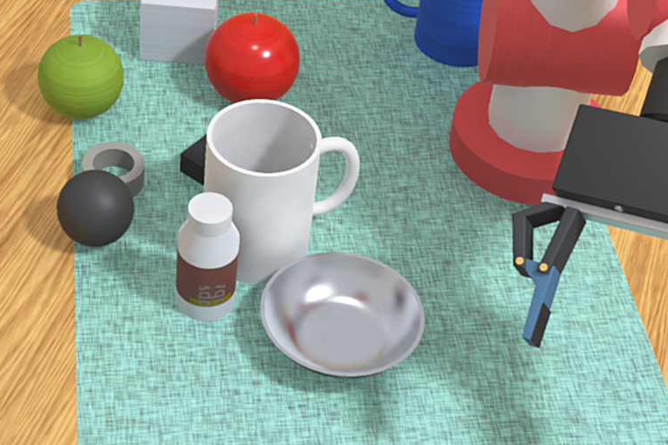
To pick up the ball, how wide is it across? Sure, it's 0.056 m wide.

0.056 m

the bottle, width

0.041 m

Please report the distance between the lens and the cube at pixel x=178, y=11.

1.27 m

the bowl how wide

0.114 m

